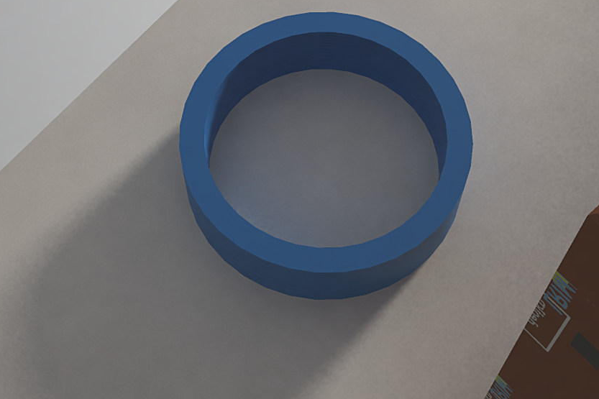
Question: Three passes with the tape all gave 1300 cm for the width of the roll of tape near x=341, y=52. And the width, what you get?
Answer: Roughly 9 cm. The 1300 cm figure must have the wrong number or unit.

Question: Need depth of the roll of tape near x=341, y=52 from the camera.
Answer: 38.7 cm.

